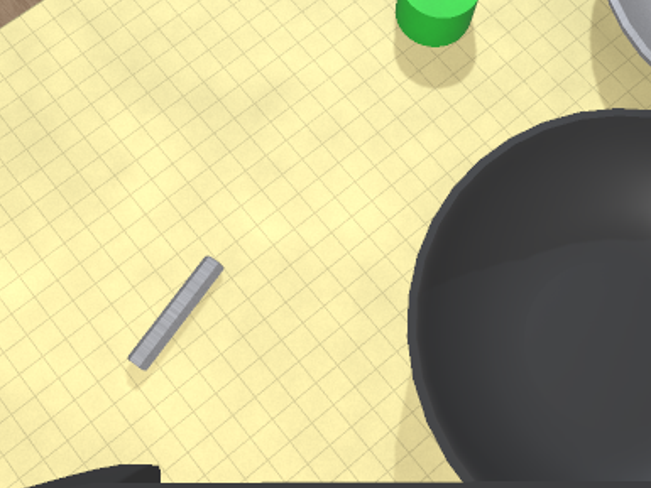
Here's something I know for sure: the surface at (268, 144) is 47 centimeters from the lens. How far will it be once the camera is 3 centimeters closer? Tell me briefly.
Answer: That would be 44 centimeters.
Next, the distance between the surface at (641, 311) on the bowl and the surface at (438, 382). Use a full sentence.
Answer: The distance from the surface at (641, 311) on the bowl to the surface at (438, 382) is 12.4 centimeters.
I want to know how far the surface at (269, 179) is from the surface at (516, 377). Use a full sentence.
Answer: The distance from the surface at (269, 179) to the surface at (516, 377) is 17.2 centimeters.
